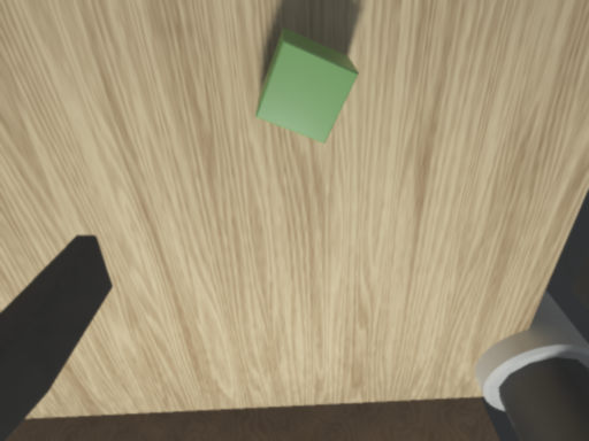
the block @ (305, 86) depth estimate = 16.2 cm.
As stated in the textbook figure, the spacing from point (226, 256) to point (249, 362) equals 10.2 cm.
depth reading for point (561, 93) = 18.2 cm.
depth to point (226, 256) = 23.3 cm.
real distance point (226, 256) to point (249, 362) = 10.2 cm.
